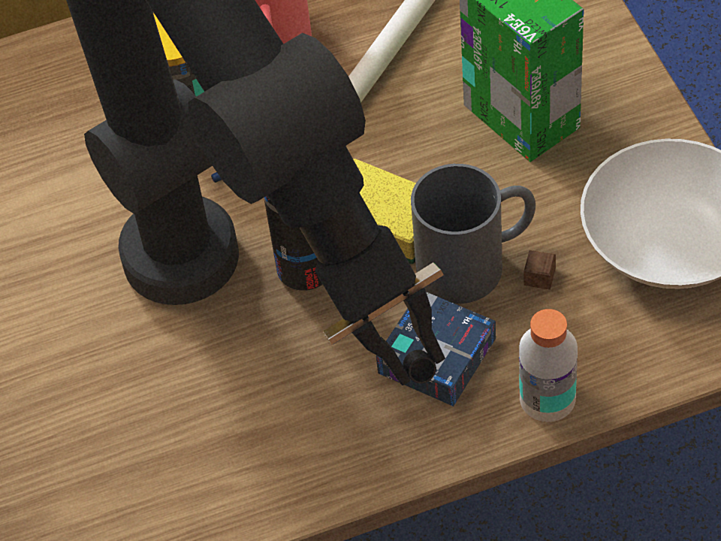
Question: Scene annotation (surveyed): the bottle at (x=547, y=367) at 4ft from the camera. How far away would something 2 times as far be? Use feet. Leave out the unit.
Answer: 8

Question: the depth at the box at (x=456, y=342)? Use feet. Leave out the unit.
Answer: 4.2

